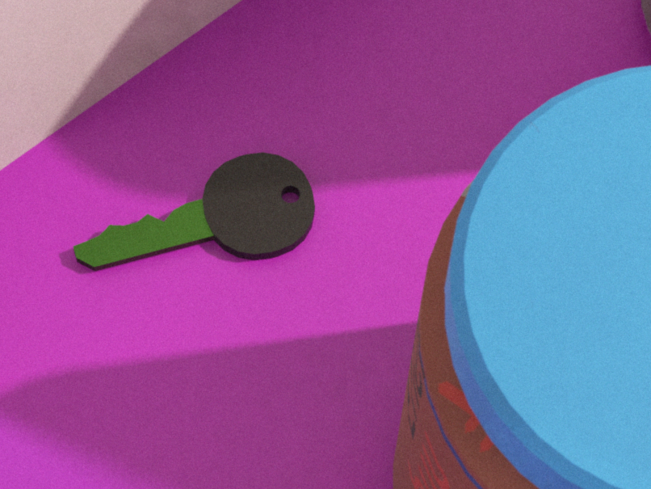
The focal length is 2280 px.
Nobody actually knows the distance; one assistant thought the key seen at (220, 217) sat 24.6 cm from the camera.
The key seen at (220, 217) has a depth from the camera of 47.1 cm.
